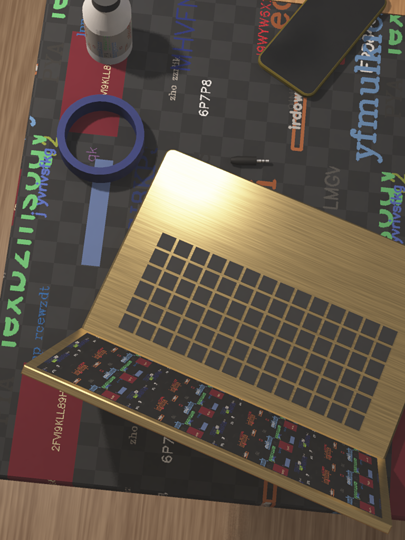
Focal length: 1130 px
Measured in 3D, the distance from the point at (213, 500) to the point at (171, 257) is 10 in.
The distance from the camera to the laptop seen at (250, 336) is 45 in.
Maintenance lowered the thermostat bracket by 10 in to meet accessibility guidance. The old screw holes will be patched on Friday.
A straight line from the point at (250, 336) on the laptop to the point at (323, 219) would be 6 in long.
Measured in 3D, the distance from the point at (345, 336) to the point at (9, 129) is 45 in.
